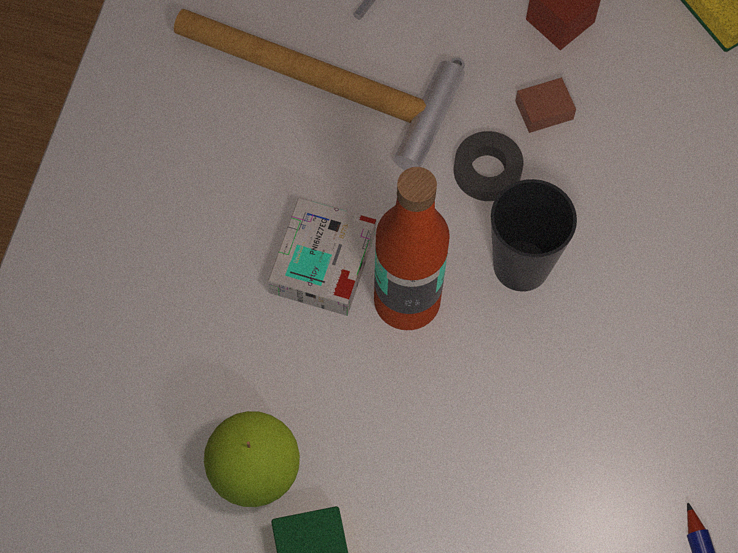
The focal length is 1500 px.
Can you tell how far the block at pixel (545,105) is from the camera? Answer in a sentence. The block at pixel (545,105) sits 140.2cm from the camera.
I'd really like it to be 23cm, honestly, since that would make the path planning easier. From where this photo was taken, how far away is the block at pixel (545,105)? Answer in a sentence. Seen from the camera, the block at pixel (545,105) lies at a depth of 140.2cm.
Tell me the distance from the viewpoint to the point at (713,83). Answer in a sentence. Relative to the camera, the point at (713,83) sits at a depth of 143.7cm.
